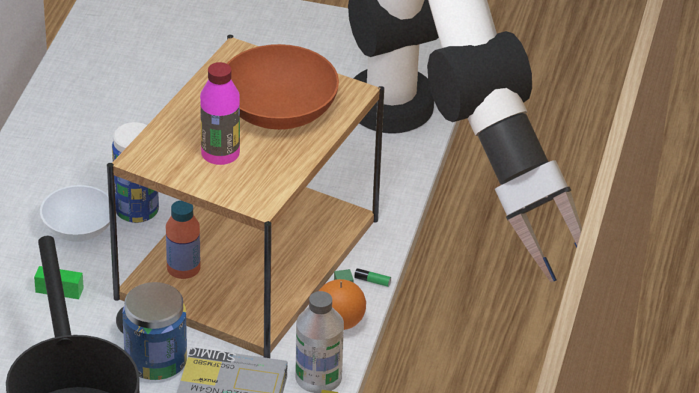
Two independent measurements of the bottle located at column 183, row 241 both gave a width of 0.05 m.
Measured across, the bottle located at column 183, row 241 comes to 0.05 m.
